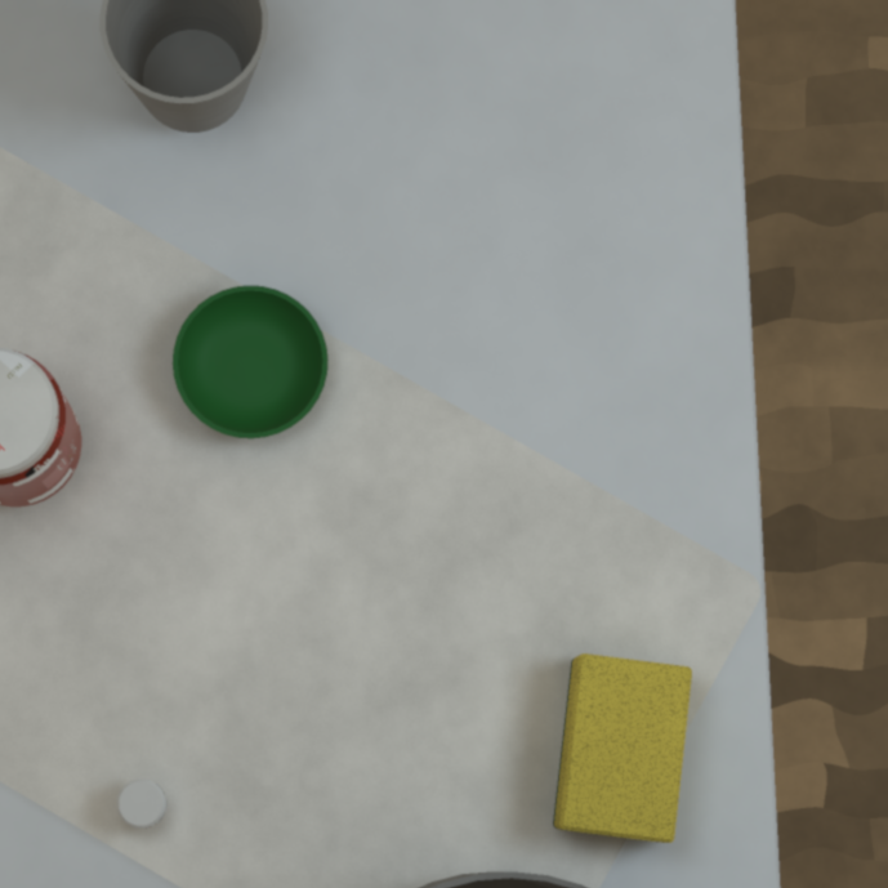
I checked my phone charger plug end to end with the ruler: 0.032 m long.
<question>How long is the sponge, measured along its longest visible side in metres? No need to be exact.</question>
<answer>About 0.1 m</answer>
